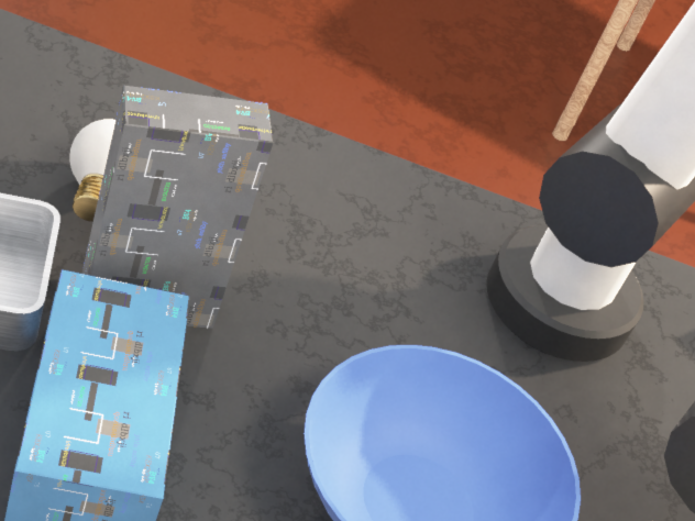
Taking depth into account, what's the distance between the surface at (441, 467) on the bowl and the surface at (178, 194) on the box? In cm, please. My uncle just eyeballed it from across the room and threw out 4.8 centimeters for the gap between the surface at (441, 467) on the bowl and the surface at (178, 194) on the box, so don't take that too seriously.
about 26.2 centimeters
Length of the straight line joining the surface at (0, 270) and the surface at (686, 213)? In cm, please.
about 178.4 centimeters
